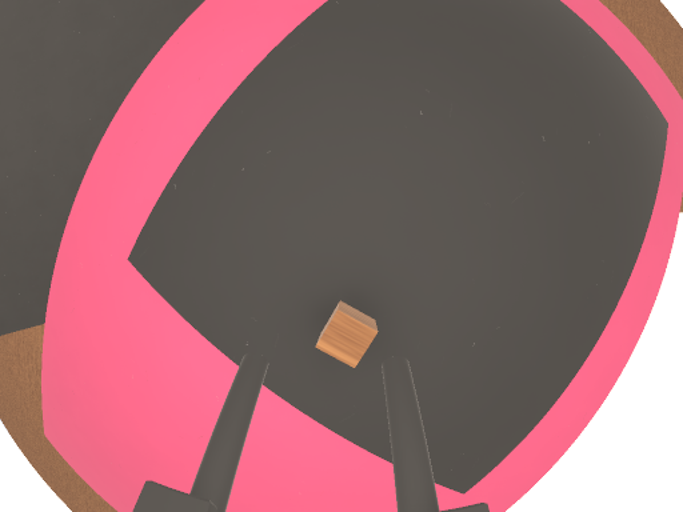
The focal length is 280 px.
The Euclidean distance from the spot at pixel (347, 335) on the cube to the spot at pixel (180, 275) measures 120 millimeters.
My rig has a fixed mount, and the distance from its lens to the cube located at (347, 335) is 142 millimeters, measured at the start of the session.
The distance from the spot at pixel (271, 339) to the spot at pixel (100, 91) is 483 millimeters.
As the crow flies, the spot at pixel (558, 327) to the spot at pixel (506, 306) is 53 millimeters.
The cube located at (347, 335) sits 142 millimeters from the camera.
